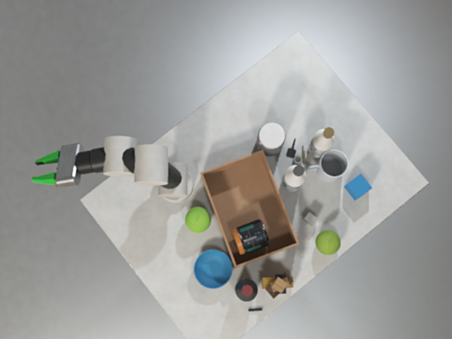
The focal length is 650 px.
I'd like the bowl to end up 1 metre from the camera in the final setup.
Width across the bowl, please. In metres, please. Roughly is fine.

approx. 0.1 metres

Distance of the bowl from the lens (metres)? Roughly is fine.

approx. 2 metres

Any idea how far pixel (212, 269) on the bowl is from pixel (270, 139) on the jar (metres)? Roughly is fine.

approx. 0.4 metres

